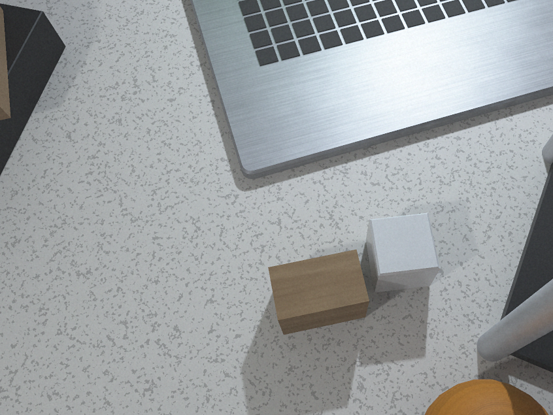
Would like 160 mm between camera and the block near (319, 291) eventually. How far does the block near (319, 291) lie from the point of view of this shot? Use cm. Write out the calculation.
True span ≈ 5.9 cm
Opposite edges: (274, 301), (364, 283)
Span in the image = √((364 - 274)² + (301 - 283)²) = 92 px
Focal length ≈ 540 px
Distance = focal length × true span / span in the image = 540 × 5.9 / 92 = 34.6 cm
